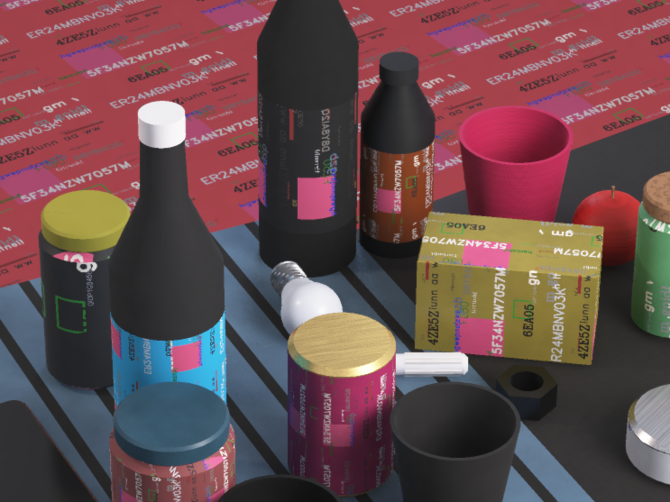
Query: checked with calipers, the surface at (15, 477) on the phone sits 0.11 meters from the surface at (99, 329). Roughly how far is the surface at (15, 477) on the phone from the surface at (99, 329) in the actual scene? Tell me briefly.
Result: It comes to 0.11 meters.
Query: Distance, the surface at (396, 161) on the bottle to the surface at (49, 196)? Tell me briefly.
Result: I get 1.57 meters.
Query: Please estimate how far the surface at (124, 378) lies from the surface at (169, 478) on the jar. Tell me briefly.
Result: Straight line: 0.09 meters.
